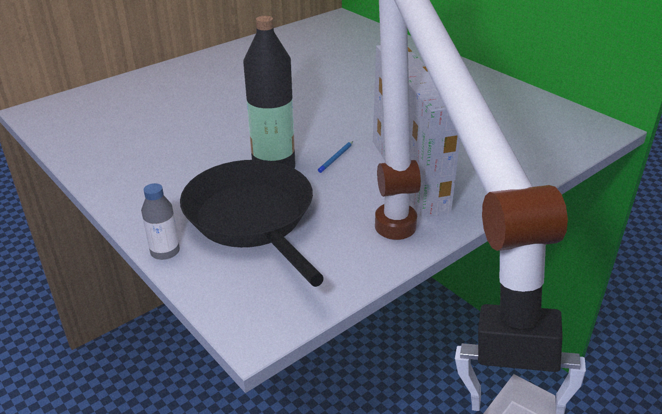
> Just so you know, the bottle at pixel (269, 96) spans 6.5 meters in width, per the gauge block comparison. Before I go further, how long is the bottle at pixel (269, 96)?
Around 0.28 meters long.
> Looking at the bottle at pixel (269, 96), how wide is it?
It looks closer to 0.08 meters, so I'd double-check that 6.5 meters.
